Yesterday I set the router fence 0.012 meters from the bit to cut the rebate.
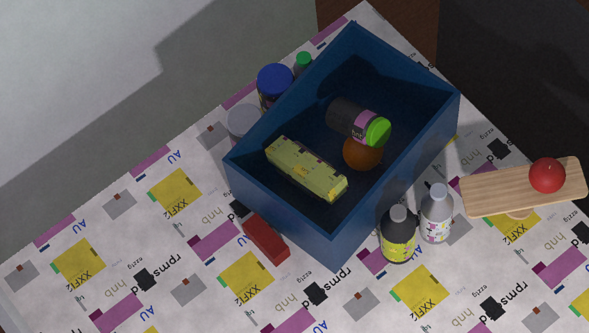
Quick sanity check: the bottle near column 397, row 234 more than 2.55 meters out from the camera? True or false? False
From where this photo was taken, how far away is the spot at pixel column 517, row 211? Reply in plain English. Maybe 2.15 meters.
